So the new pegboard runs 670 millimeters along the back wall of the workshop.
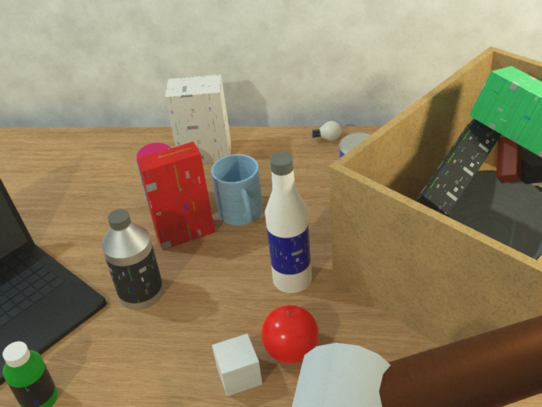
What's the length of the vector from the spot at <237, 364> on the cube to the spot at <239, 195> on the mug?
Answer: Roughly 323 millimeters
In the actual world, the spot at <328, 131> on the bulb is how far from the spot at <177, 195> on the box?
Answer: Roughly 360 millimeters
